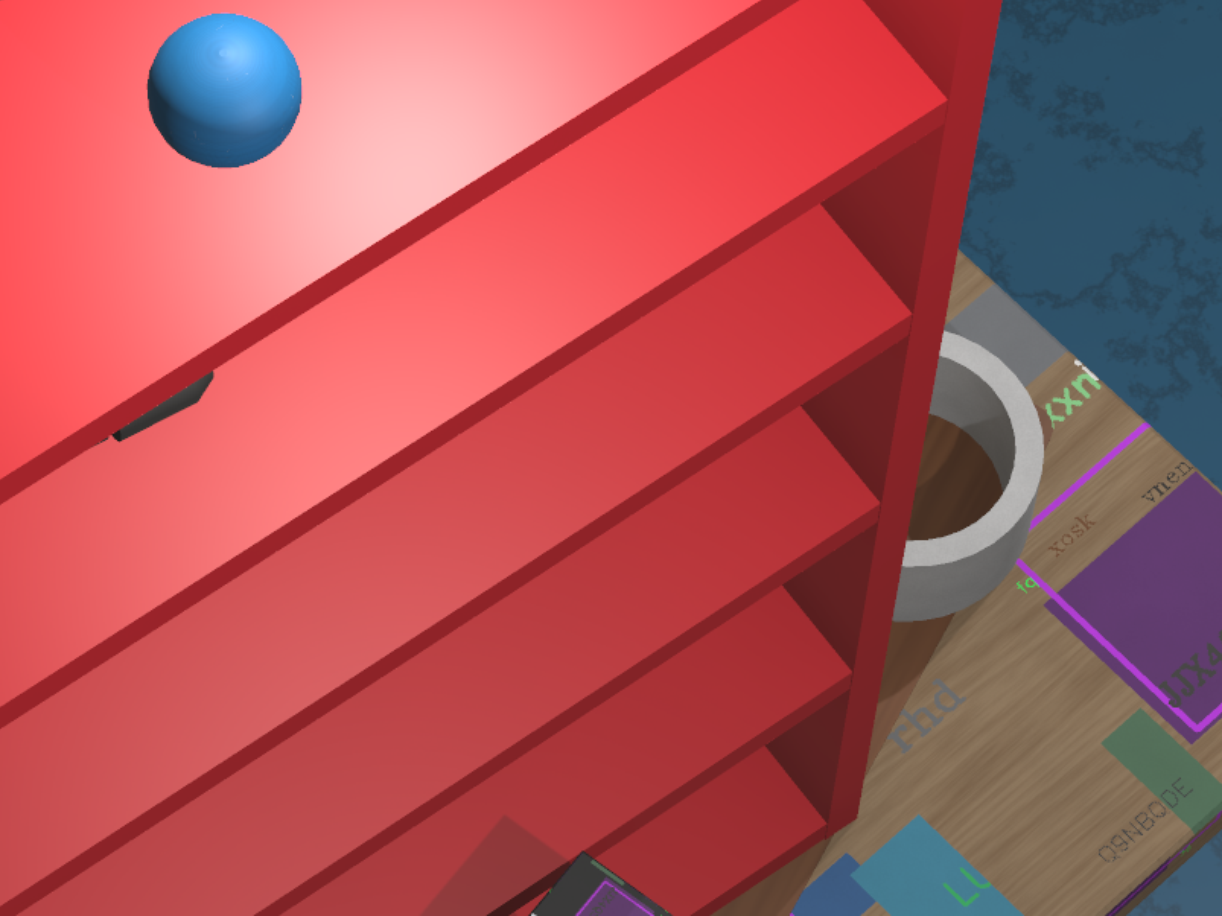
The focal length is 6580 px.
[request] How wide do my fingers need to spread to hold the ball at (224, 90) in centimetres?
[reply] About 4 centimeters
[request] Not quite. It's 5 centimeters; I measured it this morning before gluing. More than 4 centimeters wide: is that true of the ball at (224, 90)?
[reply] Yes
